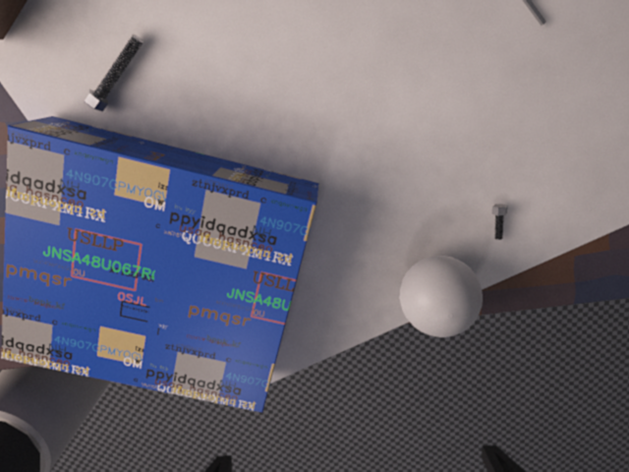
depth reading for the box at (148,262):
31 cm.
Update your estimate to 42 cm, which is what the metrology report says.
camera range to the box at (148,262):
42 cm.
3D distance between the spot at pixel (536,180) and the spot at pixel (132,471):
186.6 cm.
